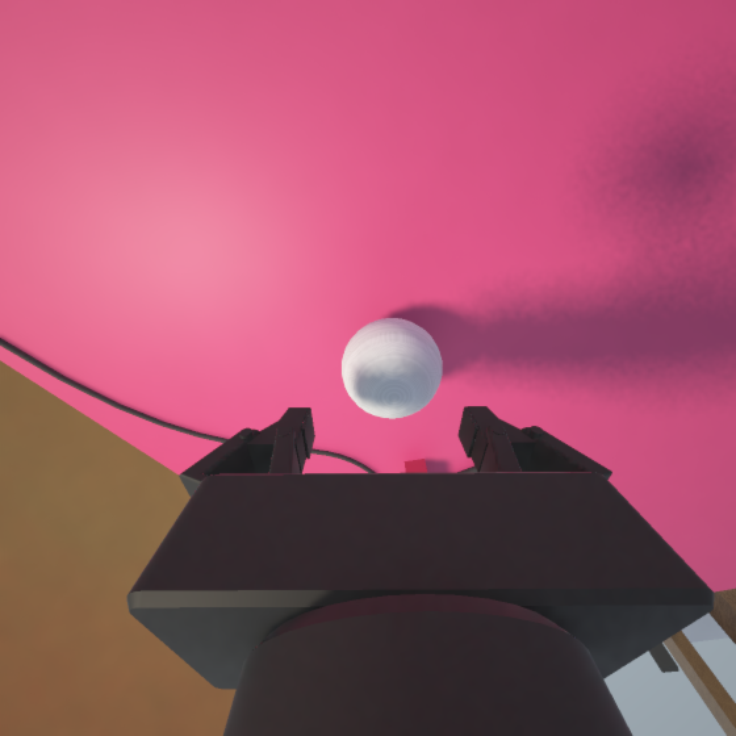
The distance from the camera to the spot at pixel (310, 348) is 20.4 cm.
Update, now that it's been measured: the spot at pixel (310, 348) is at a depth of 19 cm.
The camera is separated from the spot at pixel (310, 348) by 19 cm.
